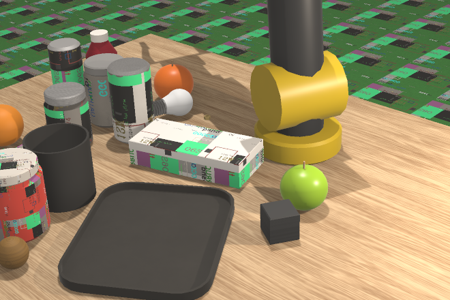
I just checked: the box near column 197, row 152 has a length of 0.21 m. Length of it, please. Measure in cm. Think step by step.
Real size ~ 21.0 cm, as given
Answer: 21.0 cm
